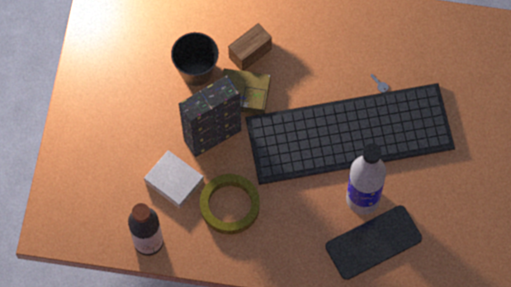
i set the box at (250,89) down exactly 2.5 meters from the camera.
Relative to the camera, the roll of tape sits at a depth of 2.45 meters.
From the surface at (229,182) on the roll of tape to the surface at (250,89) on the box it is 0.18 meters.
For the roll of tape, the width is 0.1 meters.
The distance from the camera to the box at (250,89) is 2.5 meters.
